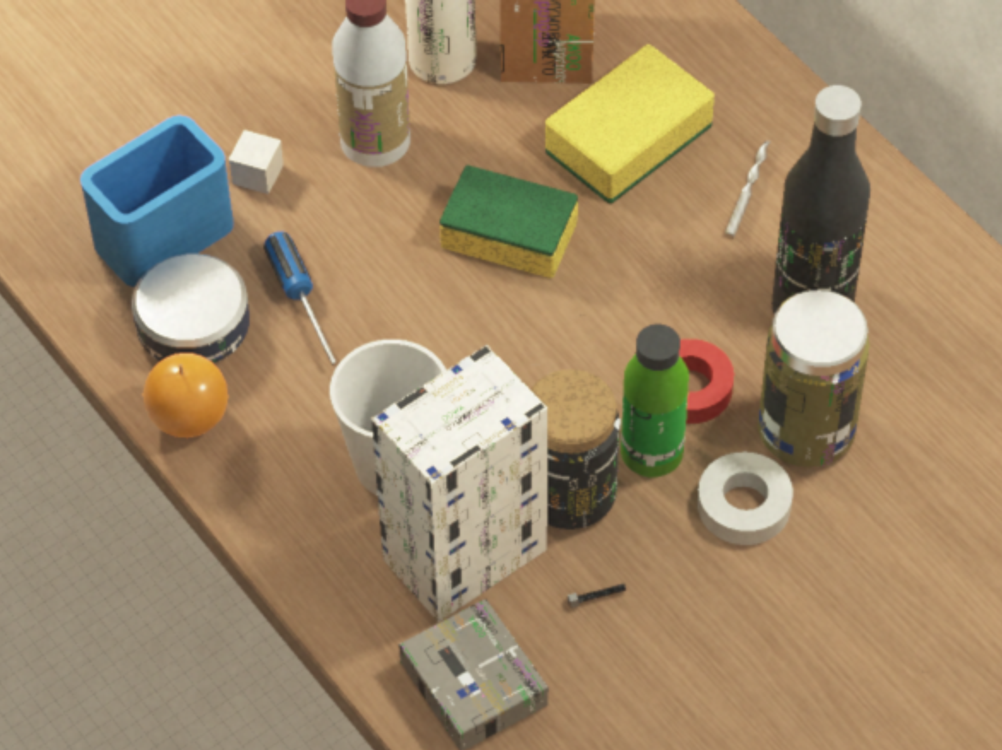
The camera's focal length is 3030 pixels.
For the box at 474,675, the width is 0.07 metres.
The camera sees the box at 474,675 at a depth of 2.04 metres.
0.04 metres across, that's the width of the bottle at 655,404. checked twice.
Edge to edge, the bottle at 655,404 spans 0.04 metres.
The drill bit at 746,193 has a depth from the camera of 2.11 metres.
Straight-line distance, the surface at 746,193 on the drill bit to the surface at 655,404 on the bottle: 0.25 metres.
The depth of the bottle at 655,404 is 1.92 metres.
